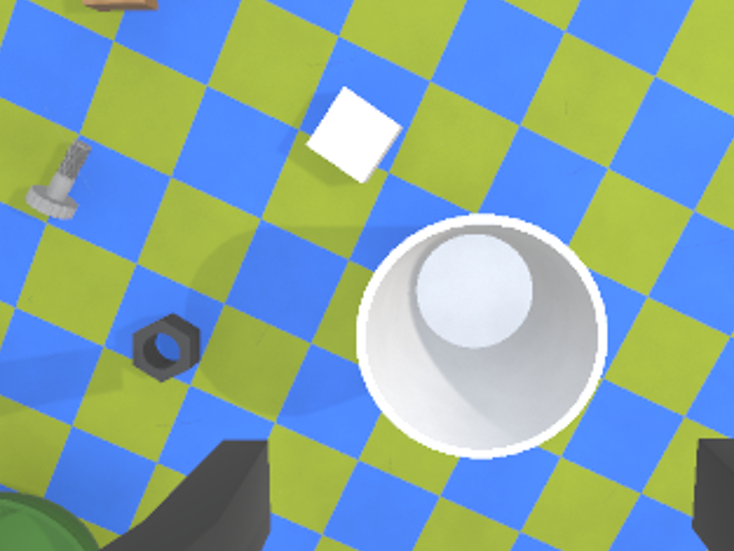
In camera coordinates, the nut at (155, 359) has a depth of 32.1 centimeters.
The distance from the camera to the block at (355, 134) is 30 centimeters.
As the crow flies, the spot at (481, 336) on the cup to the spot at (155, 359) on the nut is 16 centimeters.
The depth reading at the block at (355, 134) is 30 centimeters.
